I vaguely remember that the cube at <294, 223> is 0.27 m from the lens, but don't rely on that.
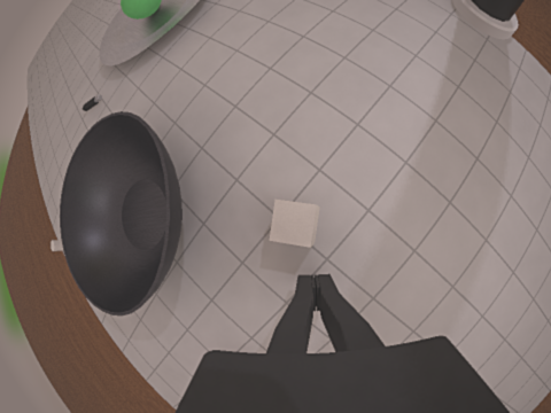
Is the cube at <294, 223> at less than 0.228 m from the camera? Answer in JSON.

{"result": true}

